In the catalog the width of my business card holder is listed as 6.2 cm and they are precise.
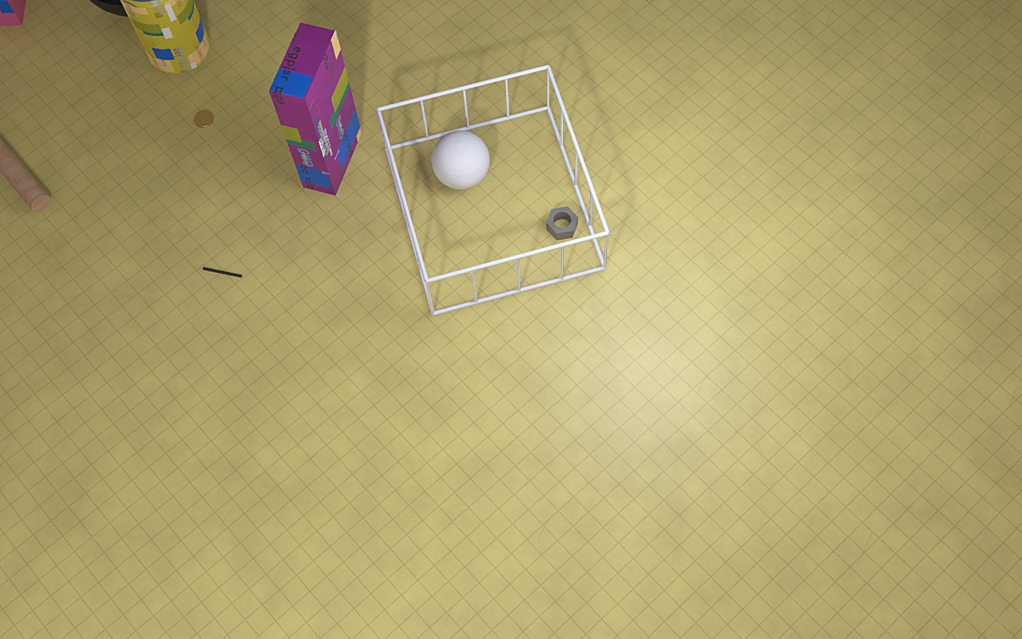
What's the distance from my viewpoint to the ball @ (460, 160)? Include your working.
Actual span ≈ 6.5 cm
Edges: (440, 139), (481, 180)
Apparent span = sqrt((481 - 440)^2 + (180 - 139)^2) = 58 px
Focal length ≈ 1250 px
Distance = focal length * actual span / apparent span = 1250 * 6.5 / 58 = 140.1 cm
